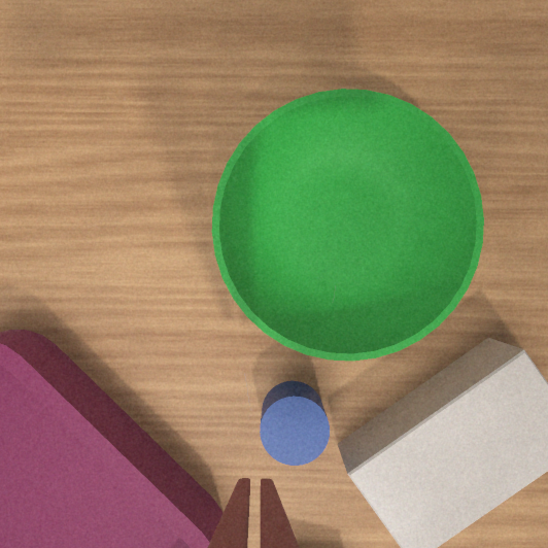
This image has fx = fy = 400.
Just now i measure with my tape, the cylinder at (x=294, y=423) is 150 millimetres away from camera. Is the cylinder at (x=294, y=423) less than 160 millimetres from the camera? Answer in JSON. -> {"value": true}
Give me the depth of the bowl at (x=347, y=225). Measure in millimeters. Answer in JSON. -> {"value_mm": 165}
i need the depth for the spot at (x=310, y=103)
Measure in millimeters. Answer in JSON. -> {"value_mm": 144}
